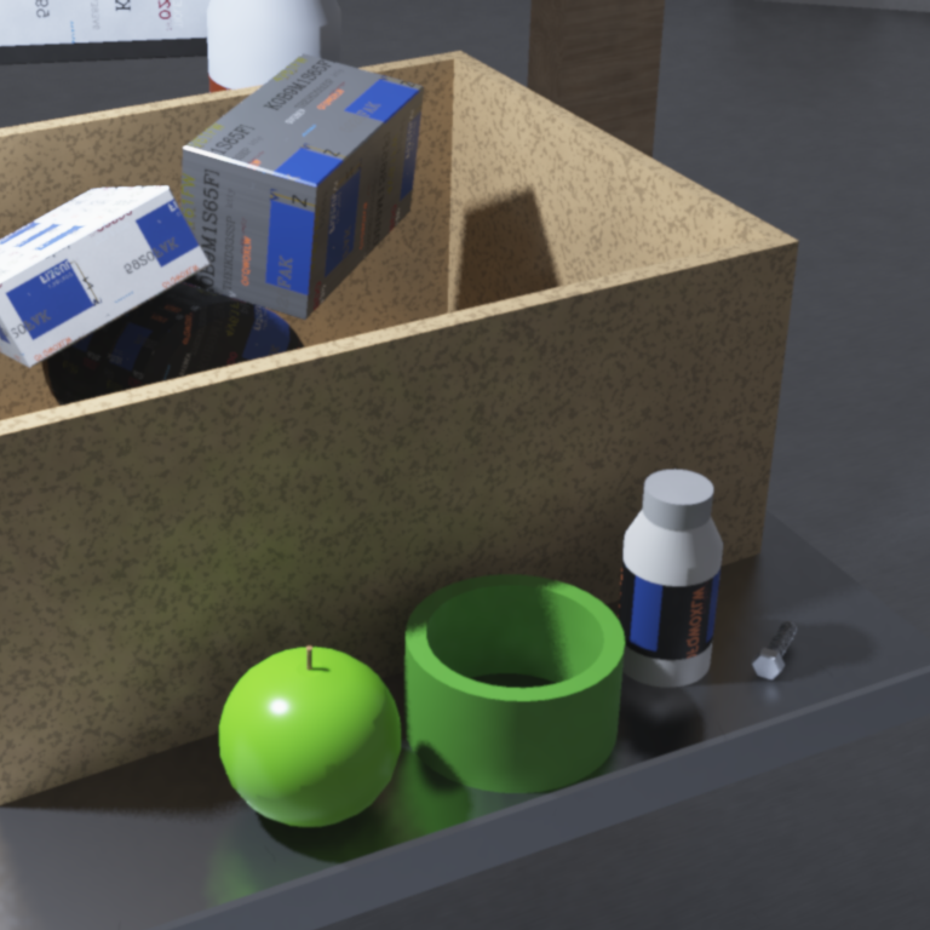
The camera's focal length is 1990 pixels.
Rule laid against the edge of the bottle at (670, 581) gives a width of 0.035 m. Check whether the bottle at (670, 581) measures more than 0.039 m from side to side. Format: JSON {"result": false}
